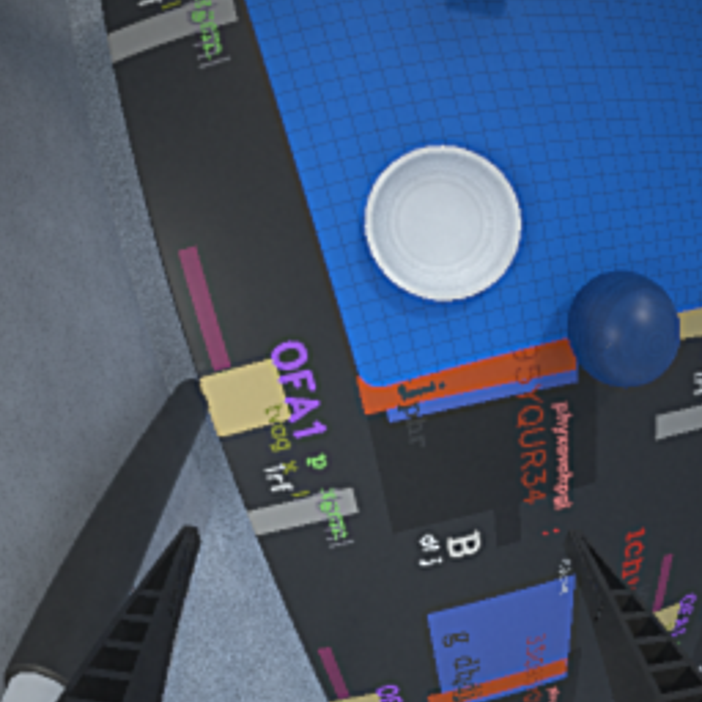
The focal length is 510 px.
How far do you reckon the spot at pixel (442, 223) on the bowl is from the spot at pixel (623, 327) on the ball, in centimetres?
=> around 10.9 cm
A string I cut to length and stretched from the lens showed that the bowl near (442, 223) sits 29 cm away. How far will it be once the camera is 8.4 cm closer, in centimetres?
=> 20.6 cm
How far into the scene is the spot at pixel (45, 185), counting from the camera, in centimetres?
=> around 74.1 cm
